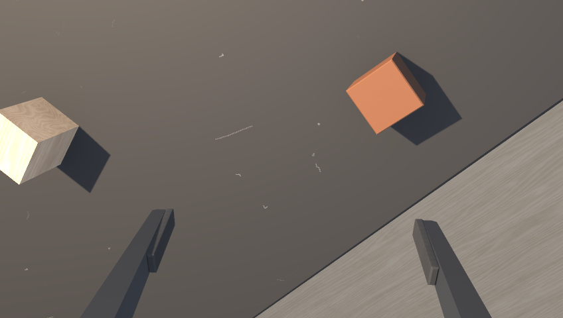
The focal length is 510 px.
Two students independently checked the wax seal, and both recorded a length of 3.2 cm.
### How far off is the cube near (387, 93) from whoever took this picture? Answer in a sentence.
I'd estimate 30.5 cm.

